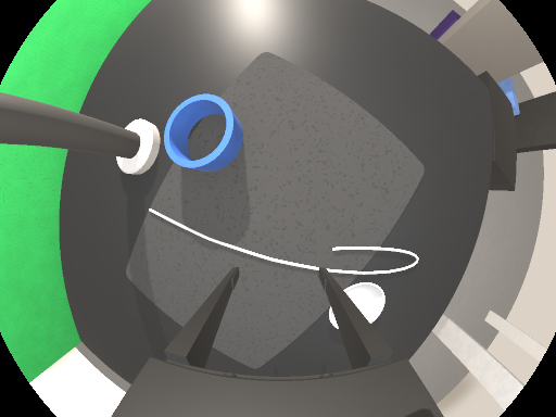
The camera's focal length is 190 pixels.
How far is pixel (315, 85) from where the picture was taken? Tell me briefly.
Around 22.6 cm.
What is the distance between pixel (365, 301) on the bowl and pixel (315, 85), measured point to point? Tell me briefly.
I'd say 32.8 cm.
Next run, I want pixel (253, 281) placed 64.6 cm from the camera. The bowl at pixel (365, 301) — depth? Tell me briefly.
The depth is 24.5 cm.
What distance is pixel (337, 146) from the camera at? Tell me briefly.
Estimated at 23.2 cm.
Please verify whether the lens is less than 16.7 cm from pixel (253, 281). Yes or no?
no
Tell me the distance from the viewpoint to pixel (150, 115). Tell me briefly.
The depth is 24 cm.
